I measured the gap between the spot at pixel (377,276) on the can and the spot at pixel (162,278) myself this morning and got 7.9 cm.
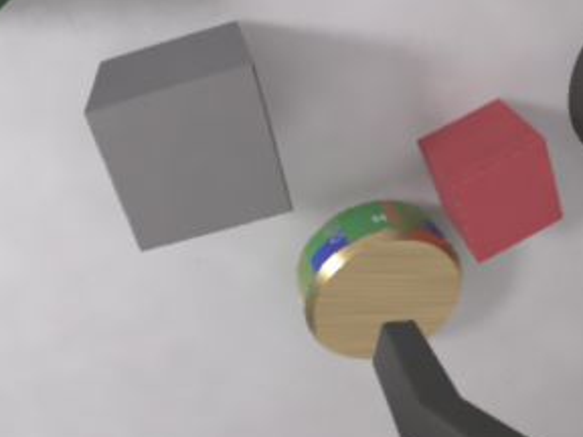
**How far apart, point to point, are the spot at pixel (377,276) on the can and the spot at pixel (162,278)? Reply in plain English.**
The Euclidean distance from the spot at pixel (377,276) on the can to the spot at pixel (162,278) measures 7.9 cm.

